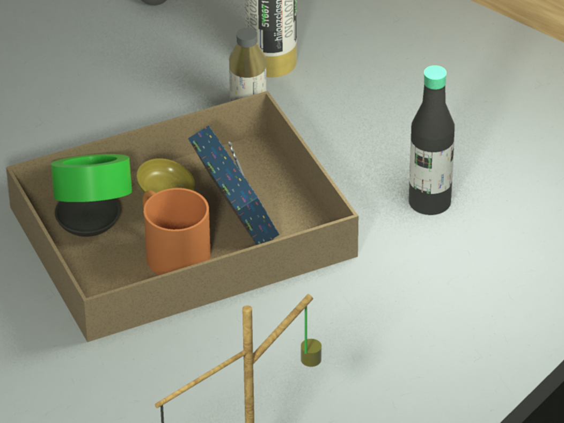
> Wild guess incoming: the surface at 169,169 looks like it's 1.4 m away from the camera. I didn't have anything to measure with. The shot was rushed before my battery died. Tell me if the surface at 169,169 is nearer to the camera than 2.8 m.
no
